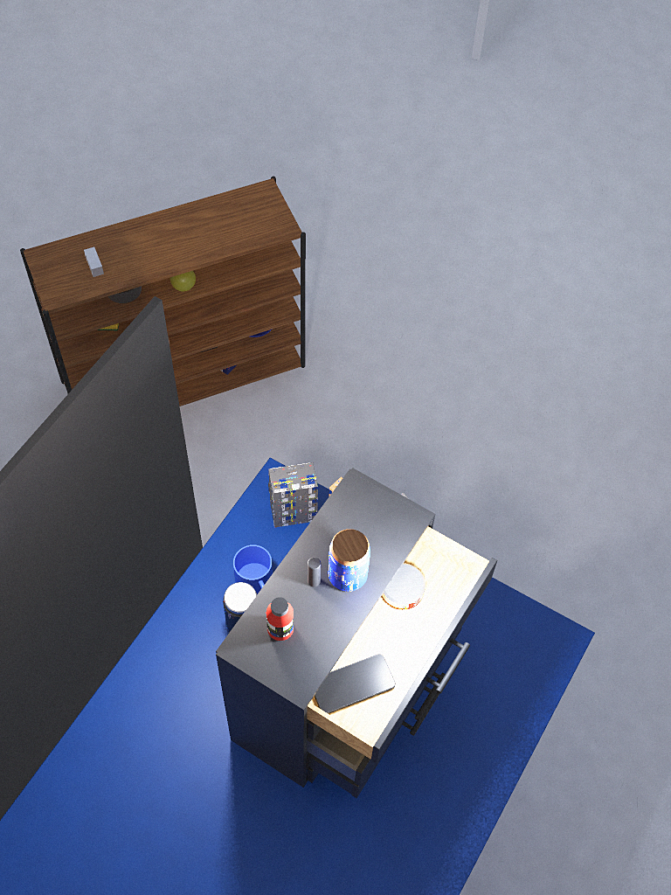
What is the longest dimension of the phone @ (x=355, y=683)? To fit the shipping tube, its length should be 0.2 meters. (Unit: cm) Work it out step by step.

Distance from the camera ≈ 210.4 cm
Opposite edges: (316, 698), (389, 669)
Apparent span = √((389 − 316)² + (698 − 669)²) = 79 px
Focal length ≈ 1160 px
Real span = distance from the camera × apparent span / focal length = 210.4 × 79 / 1160 = 14.3 cm
